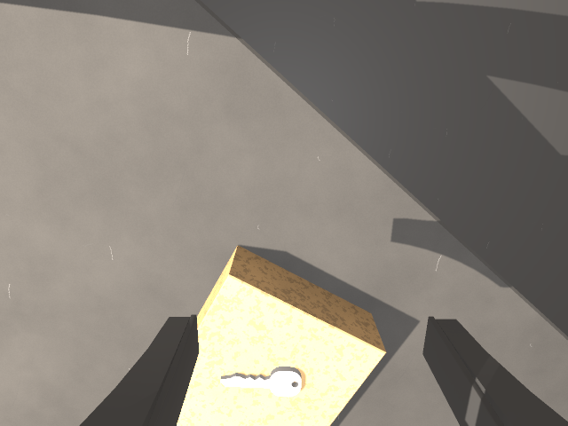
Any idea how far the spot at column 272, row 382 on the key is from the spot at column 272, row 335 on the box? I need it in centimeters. approx 2.9 cm
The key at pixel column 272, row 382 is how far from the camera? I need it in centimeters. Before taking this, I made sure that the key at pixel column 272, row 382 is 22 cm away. 22 cm from the camera.
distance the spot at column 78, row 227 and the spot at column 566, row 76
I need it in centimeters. 93.8 cm
